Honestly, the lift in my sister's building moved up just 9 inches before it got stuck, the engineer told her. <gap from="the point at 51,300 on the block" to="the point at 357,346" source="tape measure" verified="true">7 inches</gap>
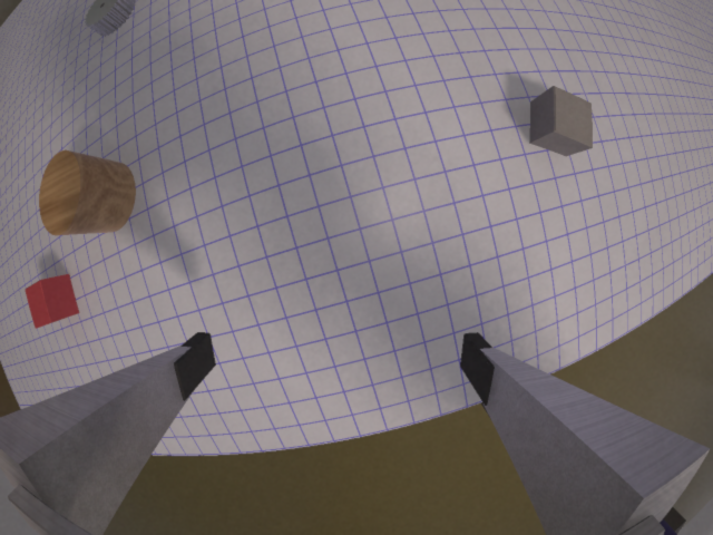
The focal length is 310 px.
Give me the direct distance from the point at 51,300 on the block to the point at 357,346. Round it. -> 7 inches
